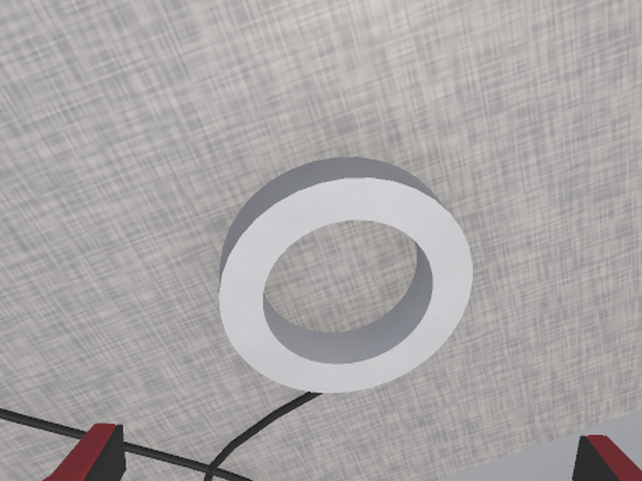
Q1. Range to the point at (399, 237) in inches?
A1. 10

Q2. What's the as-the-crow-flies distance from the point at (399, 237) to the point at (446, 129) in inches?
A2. 2.1

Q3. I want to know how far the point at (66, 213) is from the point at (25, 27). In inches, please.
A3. 2.8

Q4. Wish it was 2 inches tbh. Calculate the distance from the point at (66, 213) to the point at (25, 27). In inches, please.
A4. 2.8

